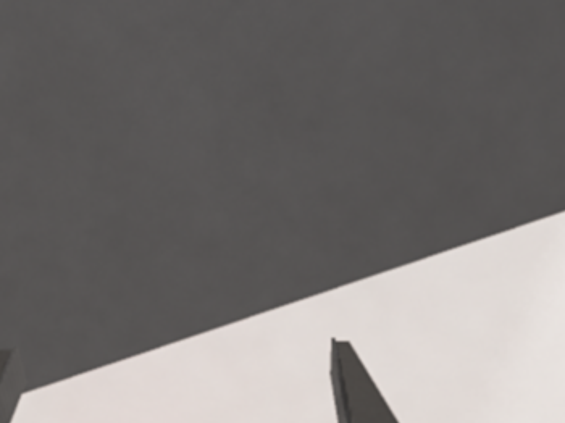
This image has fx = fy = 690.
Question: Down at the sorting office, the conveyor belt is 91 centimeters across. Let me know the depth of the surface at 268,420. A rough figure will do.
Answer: It's 134 centimeters away.

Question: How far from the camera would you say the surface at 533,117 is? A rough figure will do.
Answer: 33 centimeters from the camera.

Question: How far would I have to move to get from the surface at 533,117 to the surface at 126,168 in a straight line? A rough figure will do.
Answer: Straight line: 19 centimeters.

